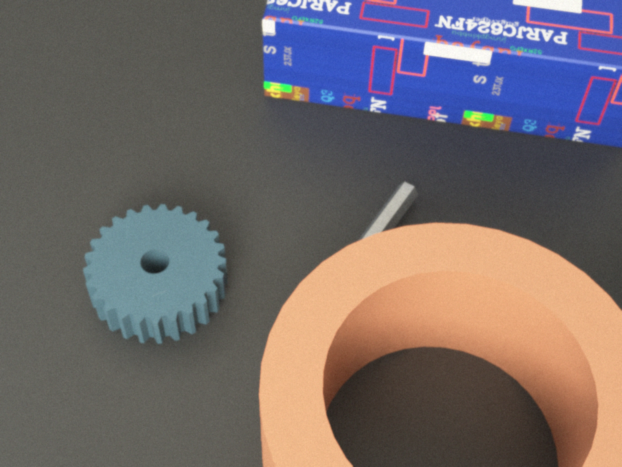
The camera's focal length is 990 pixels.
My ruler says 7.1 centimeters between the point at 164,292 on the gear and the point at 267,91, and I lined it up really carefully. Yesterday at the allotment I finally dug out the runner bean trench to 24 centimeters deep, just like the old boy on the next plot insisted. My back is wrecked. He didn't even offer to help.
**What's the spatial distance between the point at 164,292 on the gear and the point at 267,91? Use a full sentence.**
A string stretched from the point at 164,292 on the gear to the point at 267,91 would measure 7.1 centimeters.

